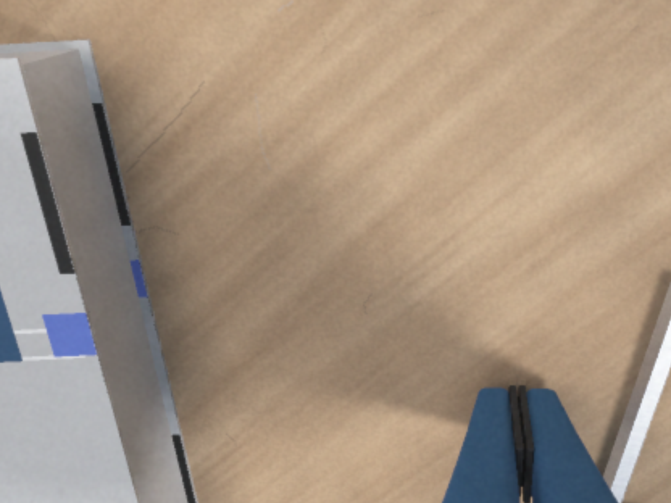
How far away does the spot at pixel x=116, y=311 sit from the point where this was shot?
156 millimetres
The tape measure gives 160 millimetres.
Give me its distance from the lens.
160 millimetres
